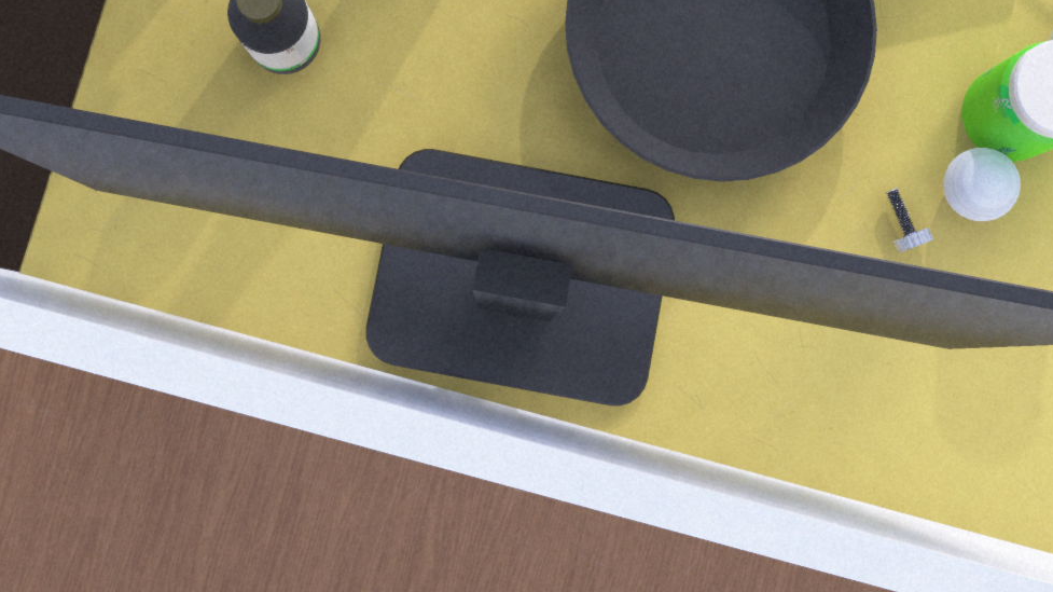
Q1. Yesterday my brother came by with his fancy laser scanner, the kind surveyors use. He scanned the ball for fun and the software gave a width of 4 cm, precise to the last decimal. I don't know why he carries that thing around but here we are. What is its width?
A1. 4 cm

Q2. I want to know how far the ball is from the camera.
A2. approx. 78 cm

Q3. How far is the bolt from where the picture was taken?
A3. approx. 80 cm

